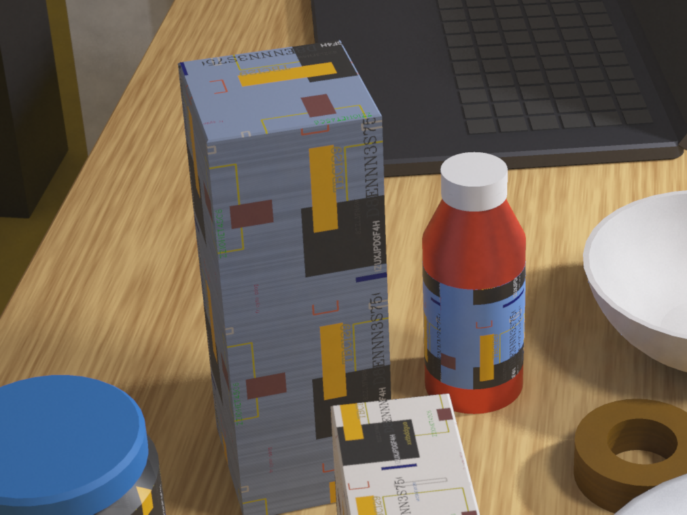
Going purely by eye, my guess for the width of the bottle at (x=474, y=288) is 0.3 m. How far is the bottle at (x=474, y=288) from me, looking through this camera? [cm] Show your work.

True size: about 4.7 cm
Endpoints: (422, 283), (525, 283)
Size in the image = 525 - 422 = 103 px
Focal length: about 1720 px
Depth = focal length * true size / size in the image = 1720 * 4.7 / 103 = 78.5 cm
